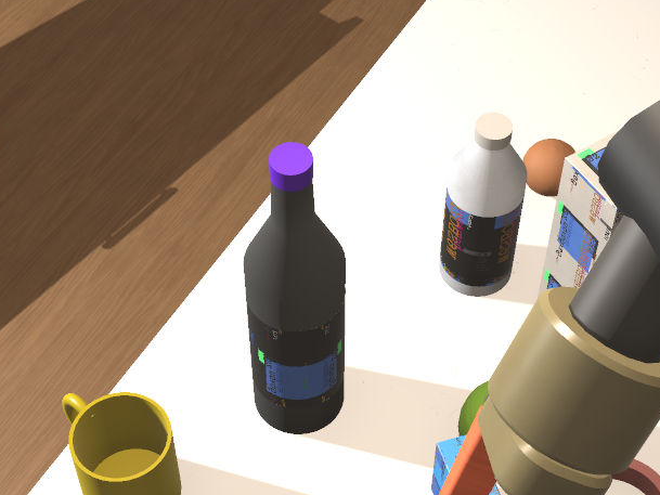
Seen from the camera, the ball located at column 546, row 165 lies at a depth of 50.5 inches.
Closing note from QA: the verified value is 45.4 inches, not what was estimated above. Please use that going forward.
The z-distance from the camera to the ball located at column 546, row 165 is 45.4 inches.
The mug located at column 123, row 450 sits 40.7 inches from the camera.
